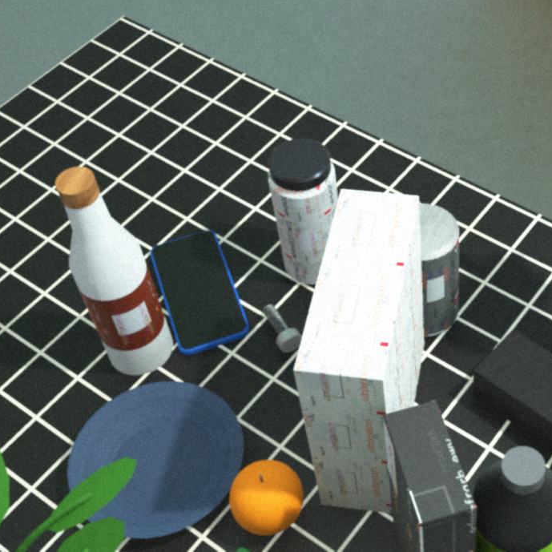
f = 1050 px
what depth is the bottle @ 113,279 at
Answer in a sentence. The bottle @ 113,279 sits about 34.2 in away.
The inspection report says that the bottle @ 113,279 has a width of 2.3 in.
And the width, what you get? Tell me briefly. According to the information above, 2.3 in.
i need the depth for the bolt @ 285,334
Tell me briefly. Depth: 38.9 in.
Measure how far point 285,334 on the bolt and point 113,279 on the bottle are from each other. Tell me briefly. Straight line: 7 in.
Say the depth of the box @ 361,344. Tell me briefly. 29.5 in.
